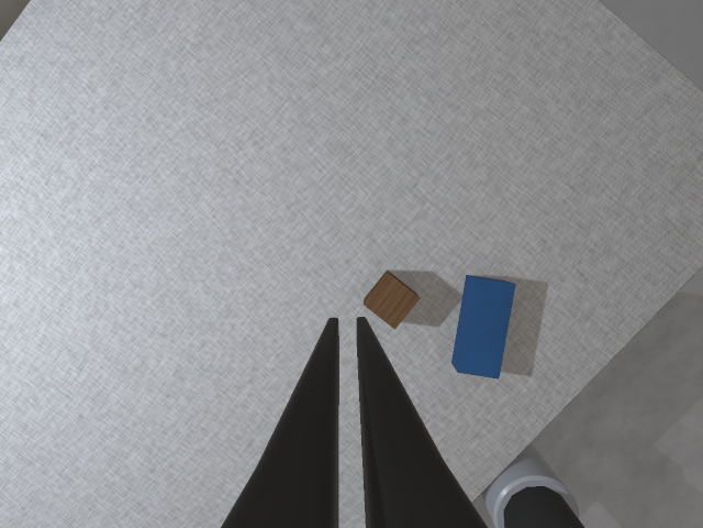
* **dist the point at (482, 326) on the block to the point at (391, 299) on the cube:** 0.097 metres.
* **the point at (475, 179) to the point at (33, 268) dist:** 0.507 metres.
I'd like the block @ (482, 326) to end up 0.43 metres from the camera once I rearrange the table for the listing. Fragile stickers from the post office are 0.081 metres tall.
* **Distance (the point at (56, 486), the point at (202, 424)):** 0.197 metres.
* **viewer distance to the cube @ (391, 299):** 0.389 metres.
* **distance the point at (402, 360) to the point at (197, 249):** 0.26 metres.
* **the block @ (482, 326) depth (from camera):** 0.395 metres.
